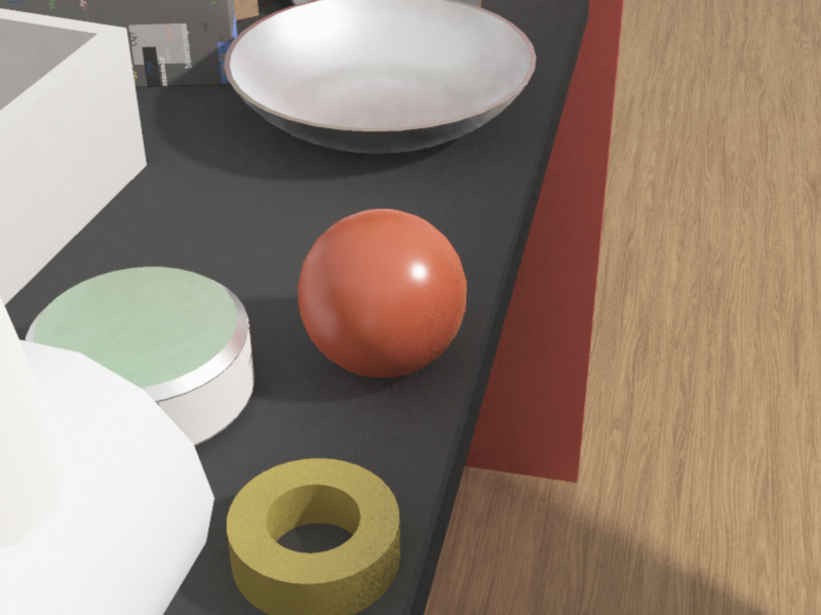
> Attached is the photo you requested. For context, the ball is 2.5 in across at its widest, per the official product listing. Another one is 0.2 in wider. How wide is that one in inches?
2.7 in.
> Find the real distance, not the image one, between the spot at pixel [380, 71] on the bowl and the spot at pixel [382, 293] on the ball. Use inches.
11 in.
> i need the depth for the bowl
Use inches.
28.7 in.
